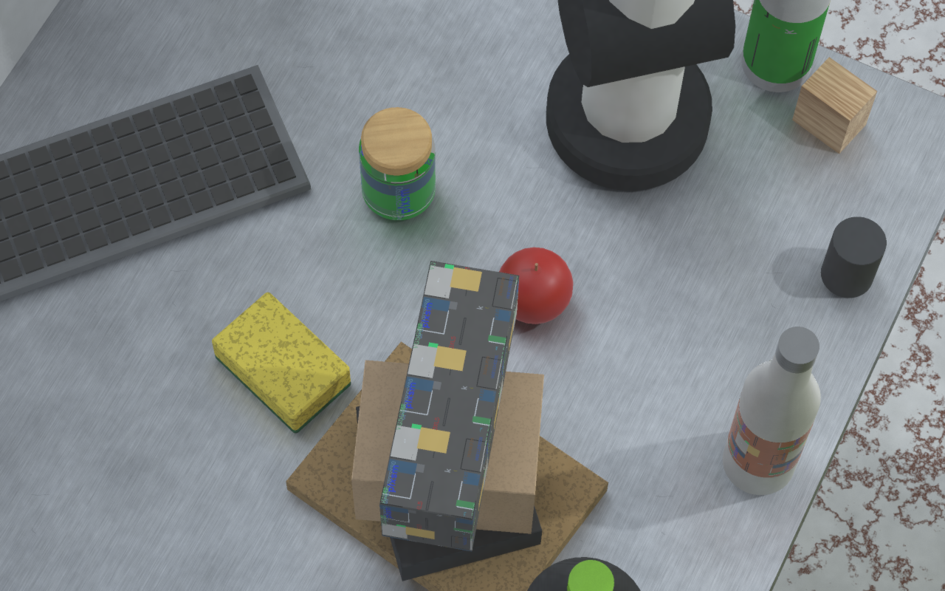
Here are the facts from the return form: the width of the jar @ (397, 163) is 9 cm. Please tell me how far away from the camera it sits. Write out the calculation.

Physical span ≈ 9.0 cm (your figure)
Edge pixels: (359, 163), (435, 163)
Span in pixels = 435 - 359 = 76 px
Focal length ≈ 2230 px
Distance from the camera = focal length · physical span / span in pixels = 2230 · 9.0 / 76 = 264.1 cm
